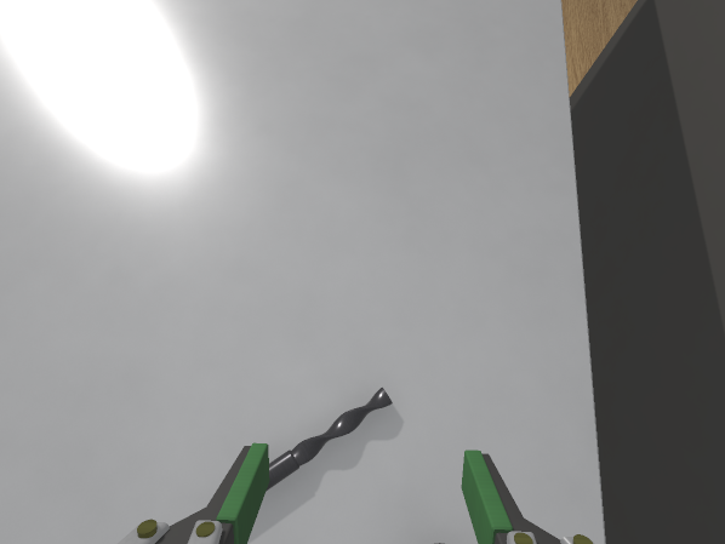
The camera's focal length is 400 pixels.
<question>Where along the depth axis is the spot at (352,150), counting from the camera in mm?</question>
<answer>Approximately 306 mm.</answer>
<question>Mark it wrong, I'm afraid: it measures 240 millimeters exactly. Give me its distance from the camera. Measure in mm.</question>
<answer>240 mm.</answer>
